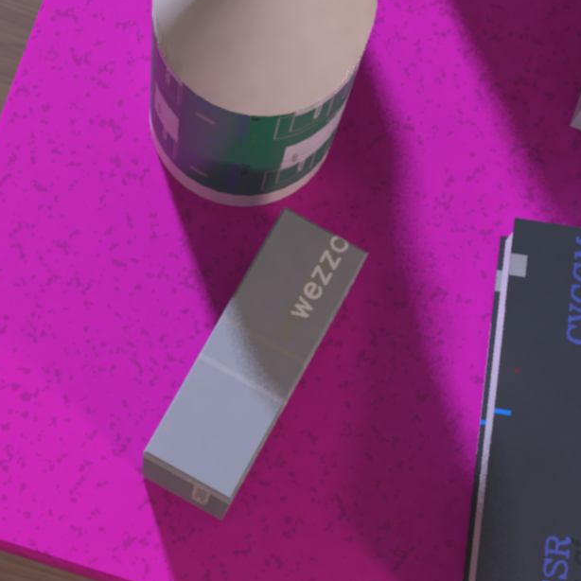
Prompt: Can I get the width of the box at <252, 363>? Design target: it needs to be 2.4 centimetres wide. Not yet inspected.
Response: 3.1 centimetres.

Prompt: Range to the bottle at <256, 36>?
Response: 54.7 centimetres.

